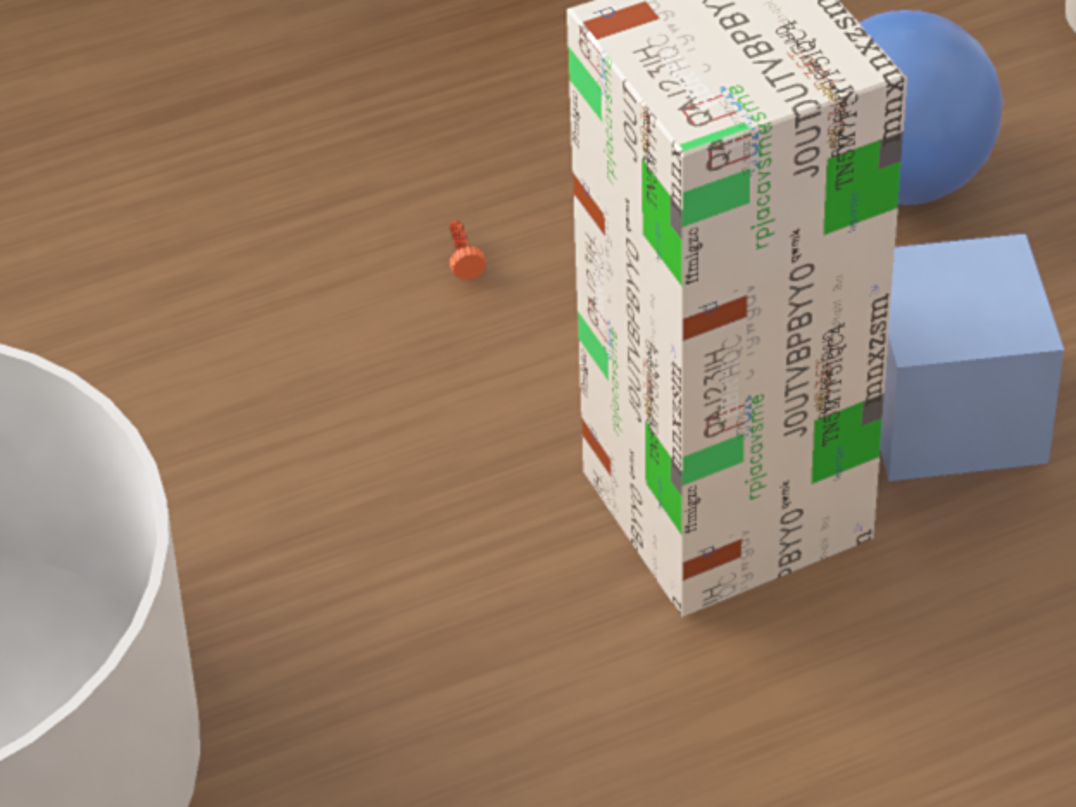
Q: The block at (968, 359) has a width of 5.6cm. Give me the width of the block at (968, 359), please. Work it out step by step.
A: Actual size ≈ 5.6 cm (from the question)
There's nothing to calculate: the width is 5.6 cm.
